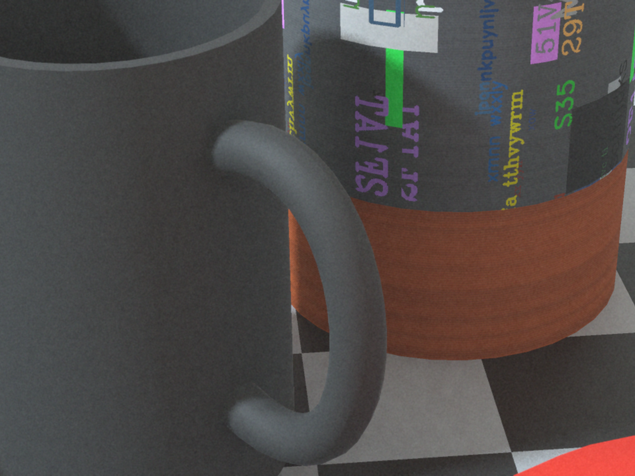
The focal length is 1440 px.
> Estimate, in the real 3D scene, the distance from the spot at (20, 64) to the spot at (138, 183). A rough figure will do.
Taking depth into account, the spot at (20, 64) and the spot at (138, 183) are 3 cm apart.
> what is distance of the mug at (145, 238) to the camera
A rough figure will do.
In camera coordinates, the mug at (145, 238) has a depth of 26 cm.
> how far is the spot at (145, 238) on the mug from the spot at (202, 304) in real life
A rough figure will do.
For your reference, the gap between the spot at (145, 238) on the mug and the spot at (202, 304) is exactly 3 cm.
The vector from the spot at (145, 238) on the mug to the spot at (202, 304) has a length of 3 cm.
